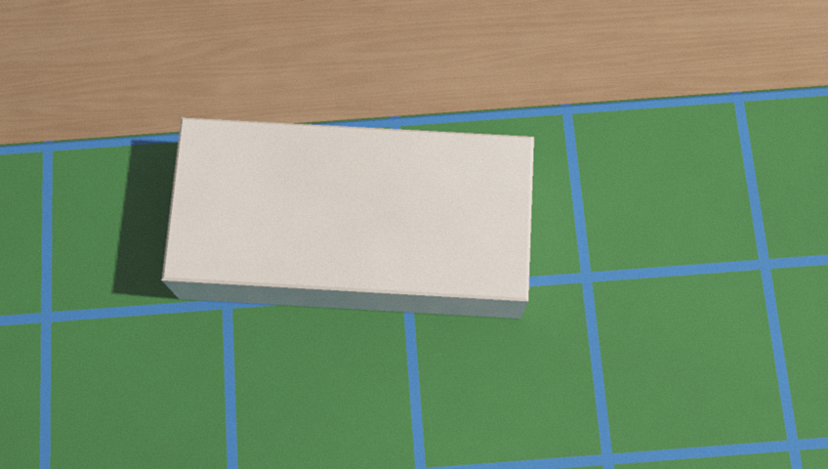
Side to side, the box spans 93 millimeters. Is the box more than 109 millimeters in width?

No

